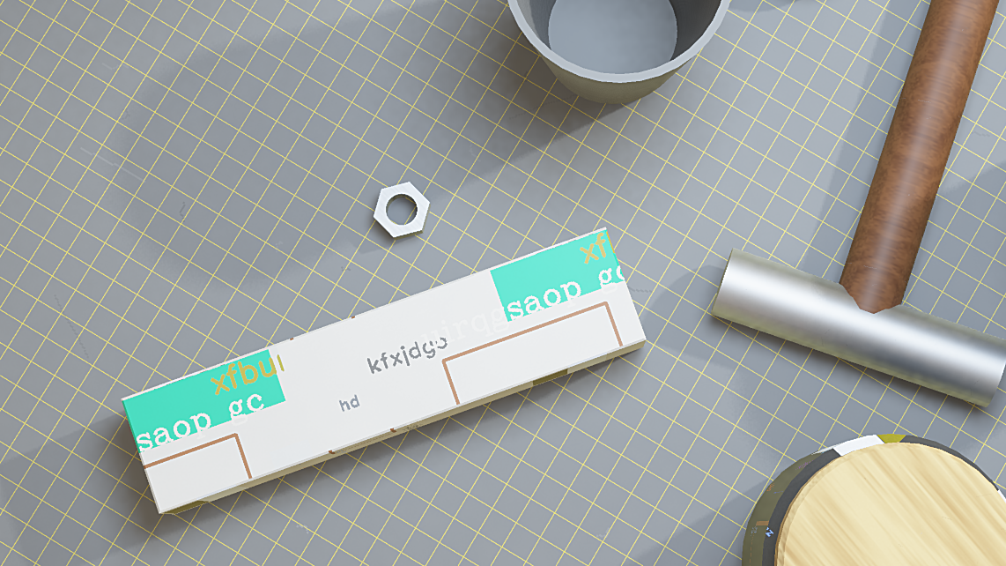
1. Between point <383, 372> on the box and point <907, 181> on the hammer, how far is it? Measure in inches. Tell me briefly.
My estimate is 8.3 inches.
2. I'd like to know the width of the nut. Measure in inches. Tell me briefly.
That'd be about 0.9 inches.
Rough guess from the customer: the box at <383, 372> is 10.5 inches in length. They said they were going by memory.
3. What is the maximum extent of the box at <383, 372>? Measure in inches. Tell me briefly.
7.5 inches.
